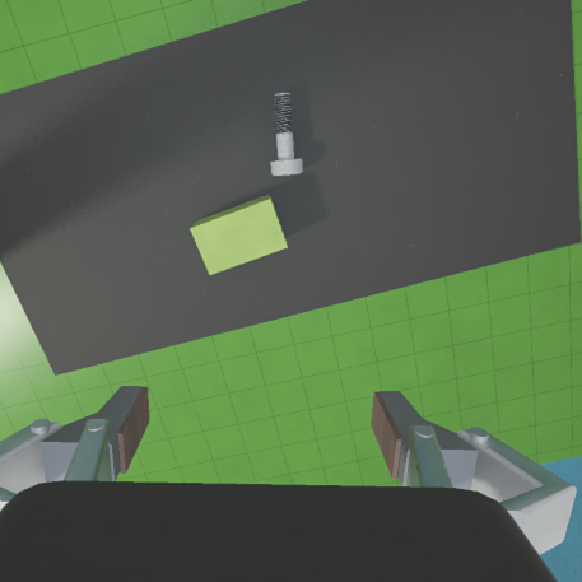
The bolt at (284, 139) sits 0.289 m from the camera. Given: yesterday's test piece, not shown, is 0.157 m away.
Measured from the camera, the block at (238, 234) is 0.295 m away.
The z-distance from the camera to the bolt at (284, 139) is 0.289 m.
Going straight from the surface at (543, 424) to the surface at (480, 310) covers 0.144 m.
